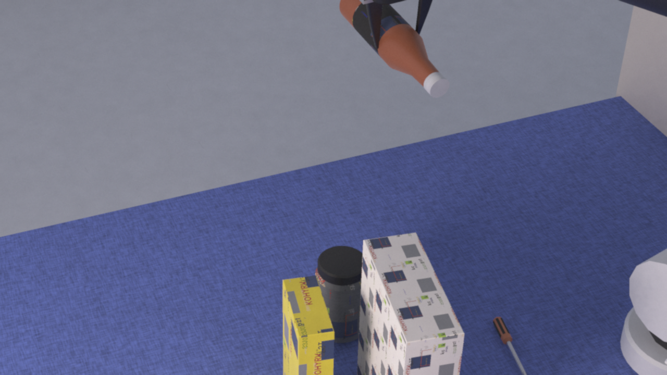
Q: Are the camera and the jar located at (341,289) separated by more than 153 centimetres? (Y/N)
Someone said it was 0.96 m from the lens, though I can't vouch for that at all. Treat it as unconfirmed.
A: N
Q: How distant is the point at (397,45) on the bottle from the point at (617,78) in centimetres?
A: 207.9 centimetres
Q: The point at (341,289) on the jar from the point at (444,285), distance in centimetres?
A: 19.5 centimetres
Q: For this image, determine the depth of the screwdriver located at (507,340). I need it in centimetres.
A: 136.1 centimetres
